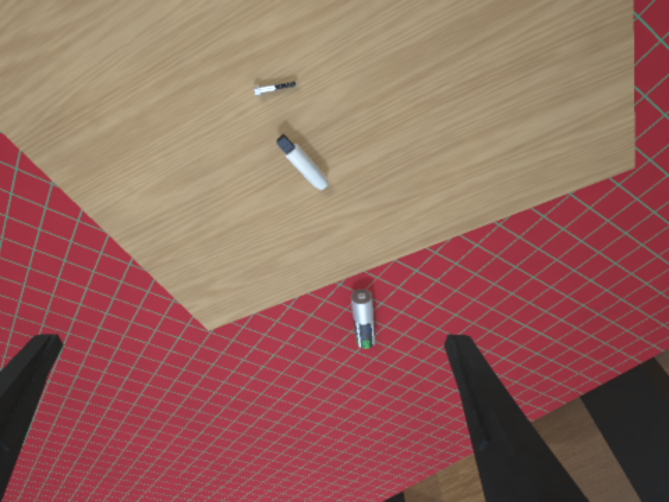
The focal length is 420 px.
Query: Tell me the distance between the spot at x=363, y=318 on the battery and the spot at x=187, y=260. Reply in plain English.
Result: Straight line: 17.9 centimeters.
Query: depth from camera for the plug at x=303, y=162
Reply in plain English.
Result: It's roughly 30.8 centimeters from the lens.
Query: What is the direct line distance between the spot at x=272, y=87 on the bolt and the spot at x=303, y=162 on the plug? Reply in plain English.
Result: approx 5.7 centimeters
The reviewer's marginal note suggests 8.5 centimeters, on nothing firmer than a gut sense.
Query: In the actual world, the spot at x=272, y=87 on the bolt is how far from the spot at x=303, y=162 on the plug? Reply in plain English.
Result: I'd say 5.7 centimeters.
